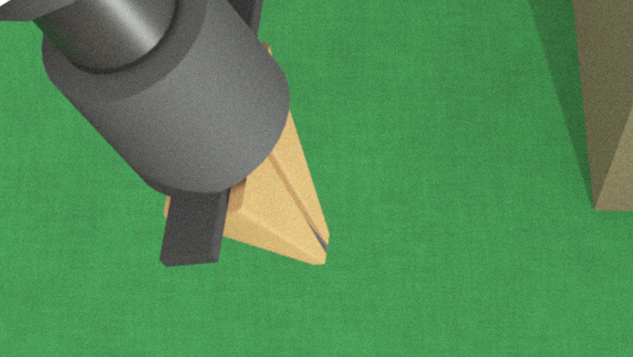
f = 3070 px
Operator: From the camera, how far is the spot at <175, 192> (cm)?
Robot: Its depth is about 102 cm.
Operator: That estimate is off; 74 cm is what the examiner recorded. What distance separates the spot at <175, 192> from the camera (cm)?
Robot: The depth is 74 cm.
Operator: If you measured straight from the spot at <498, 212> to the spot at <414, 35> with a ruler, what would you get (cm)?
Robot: 13 cm
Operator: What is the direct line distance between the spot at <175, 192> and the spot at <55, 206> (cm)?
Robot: 102 cm
